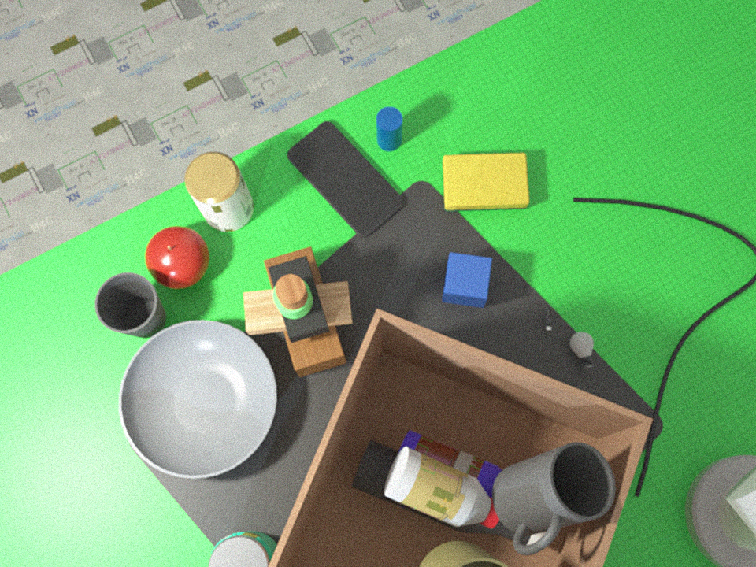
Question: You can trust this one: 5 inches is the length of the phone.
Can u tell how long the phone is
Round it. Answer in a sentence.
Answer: The span of the phone along its longest direction is 5 inches.

